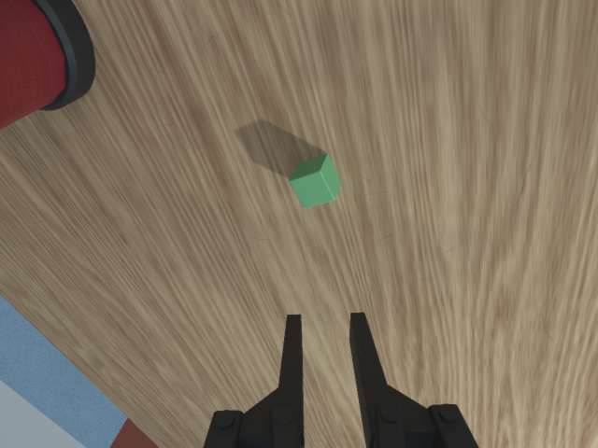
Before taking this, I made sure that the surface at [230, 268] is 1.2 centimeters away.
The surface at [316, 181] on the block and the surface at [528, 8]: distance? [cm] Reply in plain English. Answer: Just about 13.1 centimeters.
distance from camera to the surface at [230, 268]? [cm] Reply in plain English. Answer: 1.2 centimeters can't be right. It looks like about 34 centimeters.
